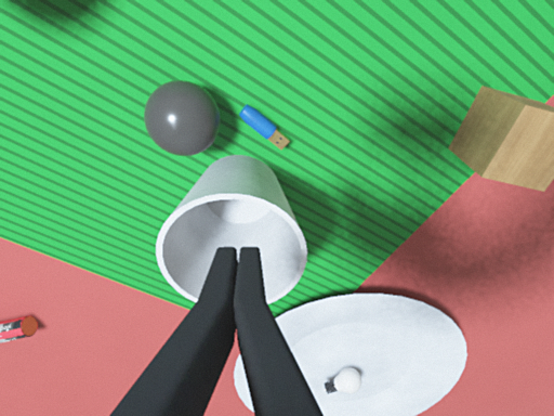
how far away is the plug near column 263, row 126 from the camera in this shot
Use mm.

About 219 mm.

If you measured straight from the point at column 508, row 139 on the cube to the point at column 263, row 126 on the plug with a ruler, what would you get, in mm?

It's about 139 mm.

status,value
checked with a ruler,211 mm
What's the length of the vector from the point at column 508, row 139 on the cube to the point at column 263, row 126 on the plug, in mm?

Straight line: 211 mm.

